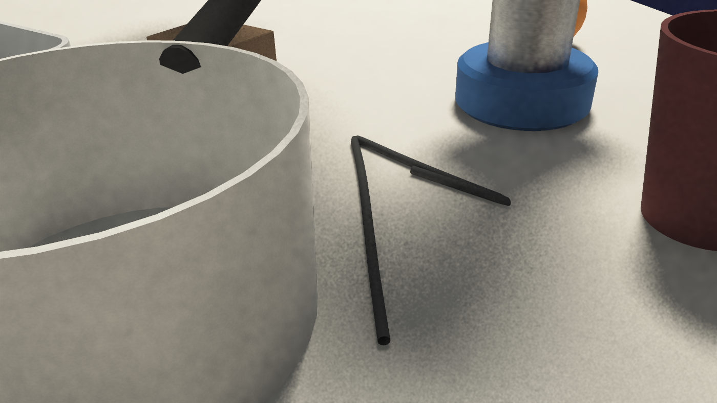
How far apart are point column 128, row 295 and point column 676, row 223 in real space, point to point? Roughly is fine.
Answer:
0.26 meters
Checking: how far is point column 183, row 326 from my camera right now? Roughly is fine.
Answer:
0.17 meters
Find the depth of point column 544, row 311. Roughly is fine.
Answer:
0.26 meters
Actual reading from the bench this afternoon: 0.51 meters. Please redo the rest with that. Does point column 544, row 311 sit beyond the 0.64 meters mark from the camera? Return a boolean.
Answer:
false
